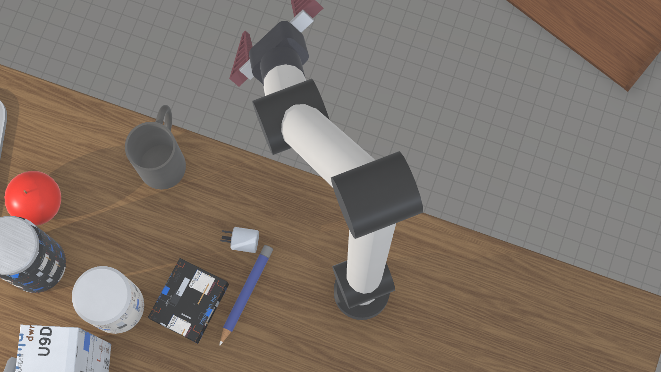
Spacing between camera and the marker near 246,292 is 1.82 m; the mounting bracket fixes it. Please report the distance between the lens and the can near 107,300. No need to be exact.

Around 1.7 m.

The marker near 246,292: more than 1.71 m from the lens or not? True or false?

True.

